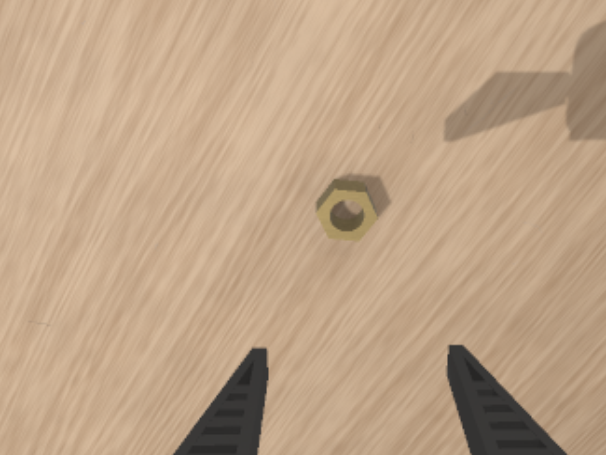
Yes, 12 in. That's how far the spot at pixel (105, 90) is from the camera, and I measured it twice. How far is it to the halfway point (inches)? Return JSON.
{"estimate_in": 6}

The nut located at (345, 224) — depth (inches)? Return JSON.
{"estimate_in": 12.9}

